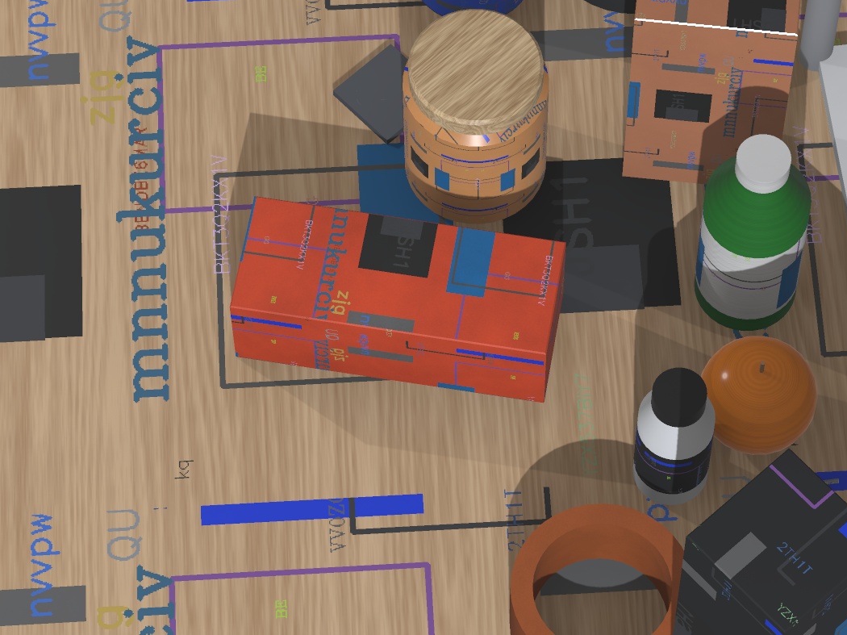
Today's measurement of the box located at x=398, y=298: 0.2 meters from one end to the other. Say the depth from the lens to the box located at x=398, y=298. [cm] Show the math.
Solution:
Real size ~ 20.0 cm (given)
Opposite edges: (237, 274), (557, 323)
Size in the image = sqrt((557 - 237)**2 + (323 - 274)**2) = 324 px
Focal length ~ 3640 px
Depth = focal length * real size / size in the image = 3640 * 20.0 / 324 = 224.7 cm
